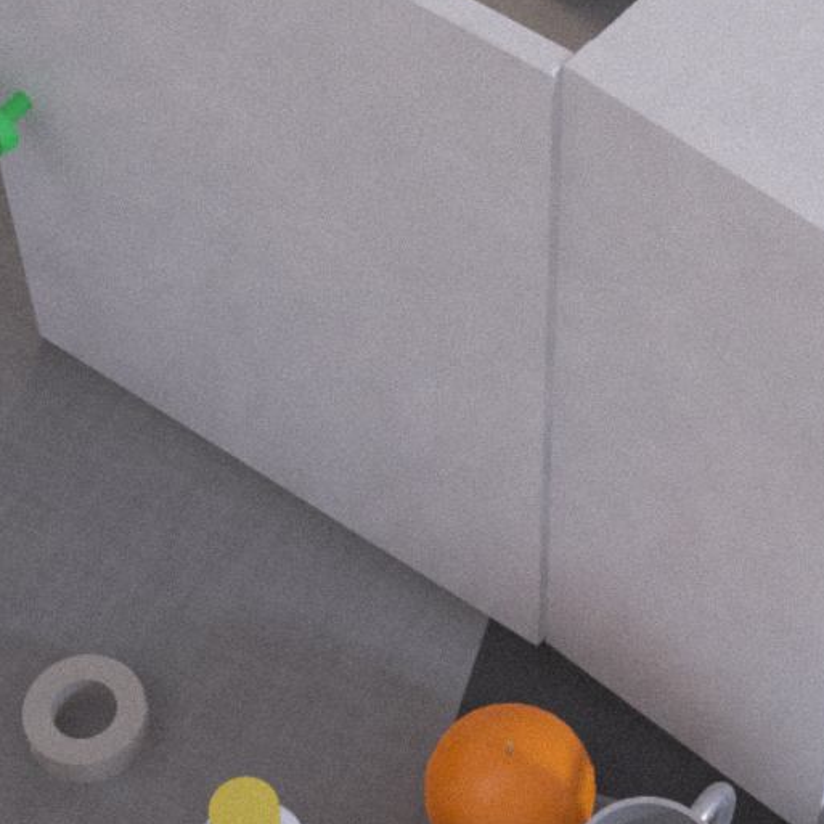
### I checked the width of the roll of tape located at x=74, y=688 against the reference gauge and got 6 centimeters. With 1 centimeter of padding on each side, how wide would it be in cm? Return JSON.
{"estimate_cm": 8}

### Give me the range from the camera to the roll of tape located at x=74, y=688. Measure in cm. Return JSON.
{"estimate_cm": 129}

